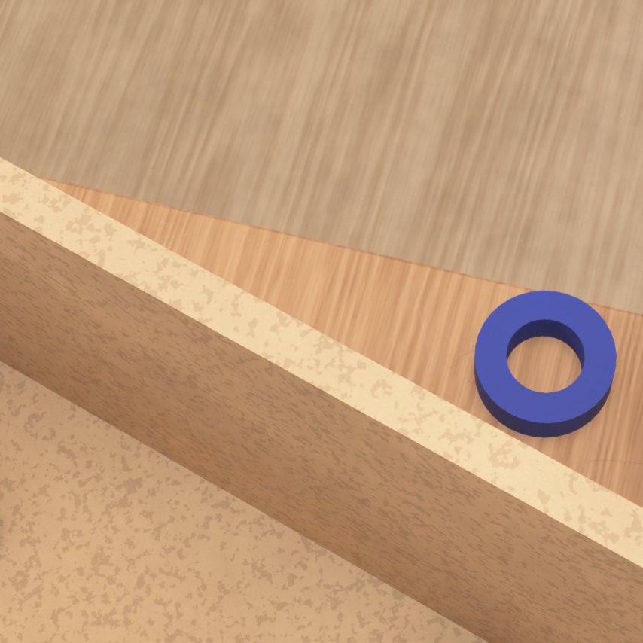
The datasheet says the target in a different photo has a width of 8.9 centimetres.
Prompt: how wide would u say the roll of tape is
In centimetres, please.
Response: 5.7 centimetres

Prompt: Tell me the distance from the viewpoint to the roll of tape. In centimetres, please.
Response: 65.1 centimetres

